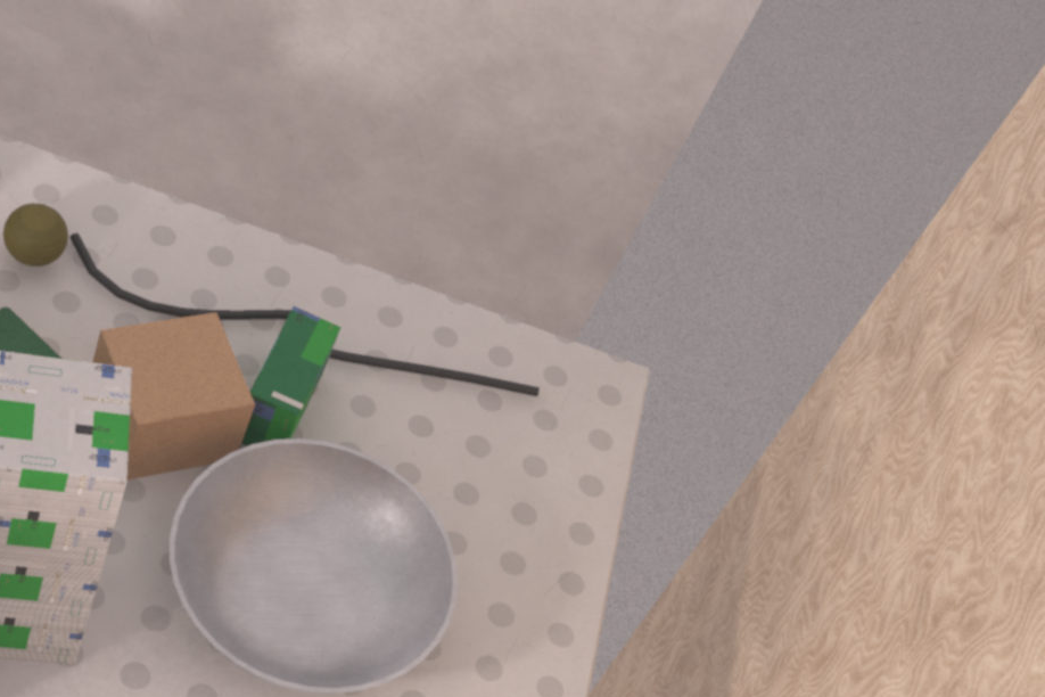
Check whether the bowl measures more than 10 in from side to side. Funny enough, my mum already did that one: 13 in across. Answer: yes
